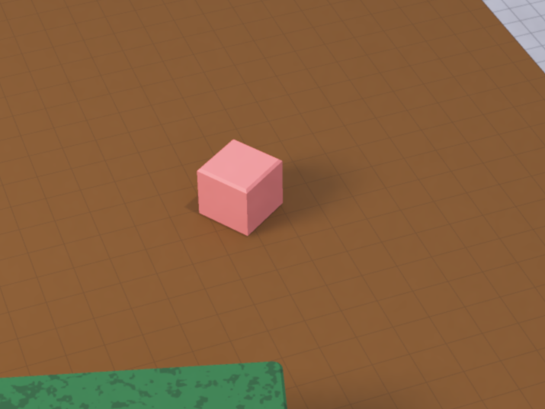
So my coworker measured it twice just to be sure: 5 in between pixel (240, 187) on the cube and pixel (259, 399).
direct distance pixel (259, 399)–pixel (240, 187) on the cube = 5 in.
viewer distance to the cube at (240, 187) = 25 in.
